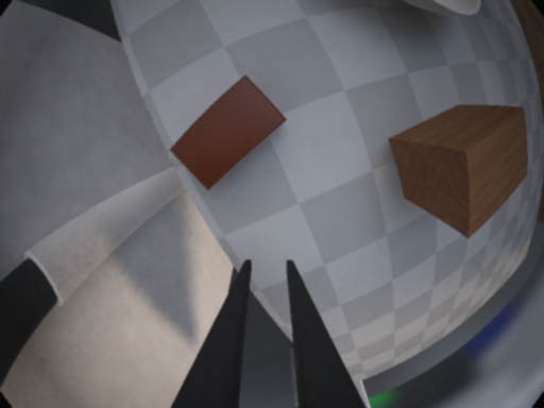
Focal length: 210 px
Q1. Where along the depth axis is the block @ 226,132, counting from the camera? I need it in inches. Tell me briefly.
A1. It's 3.7 inches away.

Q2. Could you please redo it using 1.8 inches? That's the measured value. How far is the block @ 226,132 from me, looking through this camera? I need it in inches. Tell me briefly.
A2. That's given as 1.8 inches.

